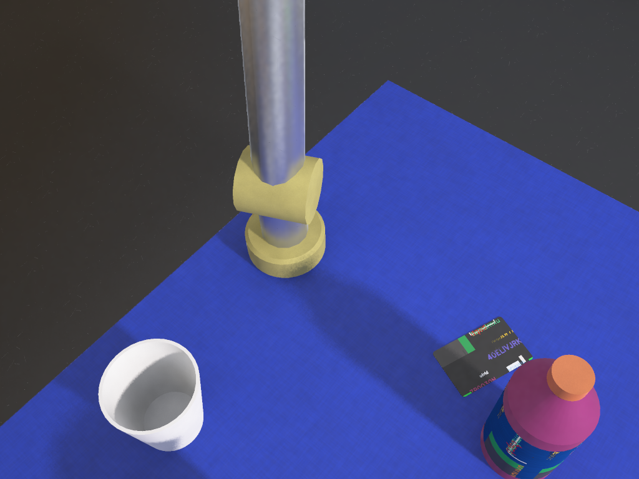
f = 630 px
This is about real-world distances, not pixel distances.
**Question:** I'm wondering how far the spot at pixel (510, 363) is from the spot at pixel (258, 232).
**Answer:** 29.4 centimeters.

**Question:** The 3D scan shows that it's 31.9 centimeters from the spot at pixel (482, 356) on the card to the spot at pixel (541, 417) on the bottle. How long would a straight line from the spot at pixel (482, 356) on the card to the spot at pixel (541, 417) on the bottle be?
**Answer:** 31.9 centimeters.

